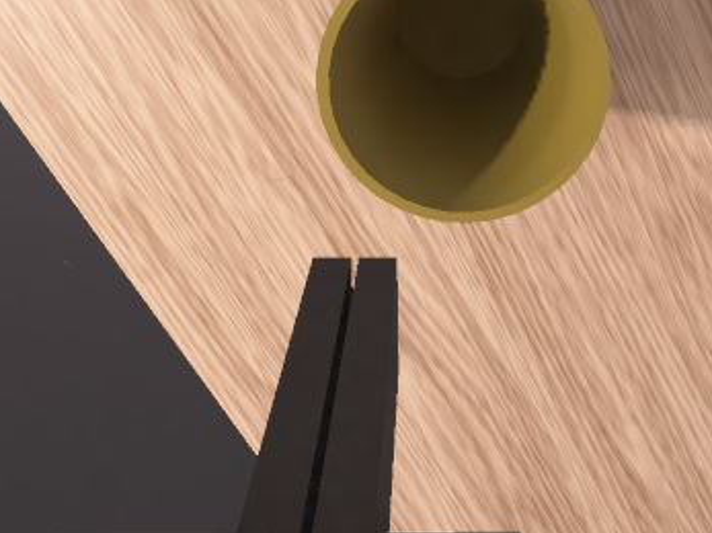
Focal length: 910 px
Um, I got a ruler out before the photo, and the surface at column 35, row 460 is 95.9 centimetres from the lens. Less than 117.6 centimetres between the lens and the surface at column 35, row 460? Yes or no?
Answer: Yes
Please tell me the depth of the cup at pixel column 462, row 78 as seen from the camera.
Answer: That's 22.9 centimetres.
